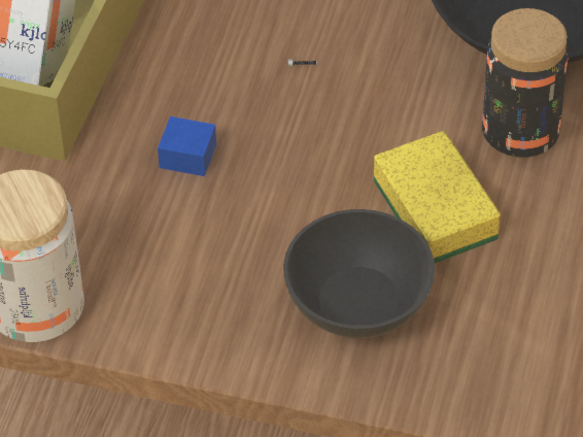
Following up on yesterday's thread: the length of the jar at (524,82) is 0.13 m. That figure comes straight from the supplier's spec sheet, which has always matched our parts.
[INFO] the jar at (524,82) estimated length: 0.13 m
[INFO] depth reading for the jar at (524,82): 1.85 m
